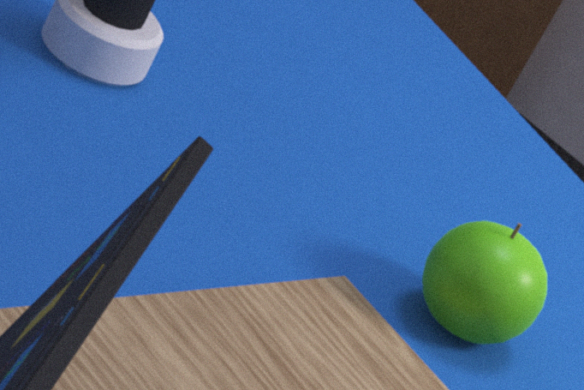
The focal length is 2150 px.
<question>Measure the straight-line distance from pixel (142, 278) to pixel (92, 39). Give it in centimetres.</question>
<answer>20.3 cm</answer>
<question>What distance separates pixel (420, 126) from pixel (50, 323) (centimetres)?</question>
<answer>76 cm</answer>
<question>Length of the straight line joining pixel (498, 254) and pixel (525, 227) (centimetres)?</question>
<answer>19.9 cm</answer>
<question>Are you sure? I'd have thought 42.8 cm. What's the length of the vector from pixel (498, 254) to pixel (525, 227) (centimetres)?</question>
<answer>19.9 cm</answer>
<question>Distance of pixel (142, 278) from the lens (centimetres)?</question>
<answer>117.5 cm</answer>
